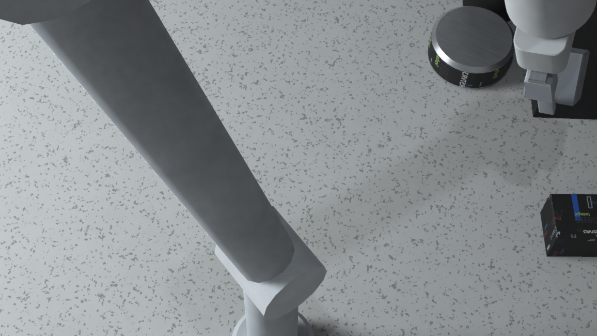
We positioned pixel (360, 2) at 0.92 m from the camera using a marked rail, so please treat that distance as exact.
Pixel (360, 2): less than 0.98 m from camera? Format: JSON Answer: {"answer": true}
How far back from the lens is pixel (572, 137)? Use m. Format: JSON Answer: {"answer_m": 0.84}
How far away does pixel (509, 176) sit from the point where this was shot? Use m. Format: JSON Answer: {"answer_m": 0.82}
